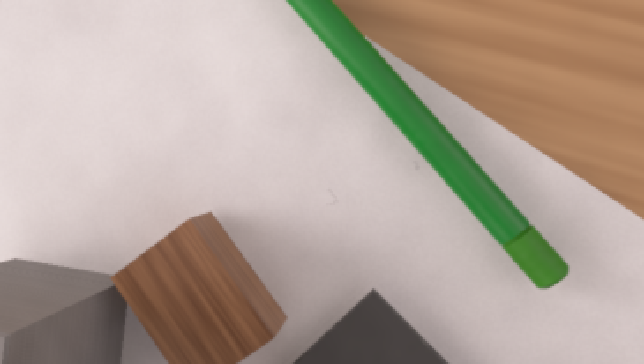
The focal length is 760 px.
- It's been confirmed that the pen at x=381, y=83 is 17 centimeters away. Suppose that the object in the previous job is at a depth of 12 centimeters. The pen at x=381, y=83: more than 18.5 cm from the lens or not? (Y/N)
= N
